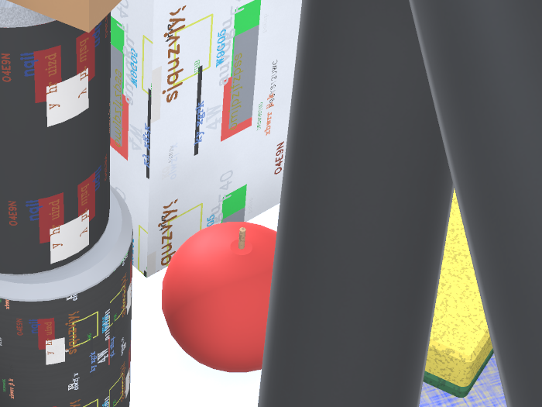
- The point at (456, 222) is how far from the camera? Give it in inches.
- 31.7 inches
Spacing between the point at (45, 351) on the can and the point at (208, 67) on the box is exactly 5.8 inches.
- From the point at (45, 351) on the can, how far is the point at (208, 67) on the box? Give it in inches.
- 5.8 inches
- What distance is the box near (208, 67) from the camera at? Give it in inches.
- 29.2 inches
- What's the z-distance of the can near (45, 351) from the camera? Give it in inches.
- 26.1 inches
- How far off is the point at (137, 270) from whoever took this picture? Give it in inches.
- 31.7 inches
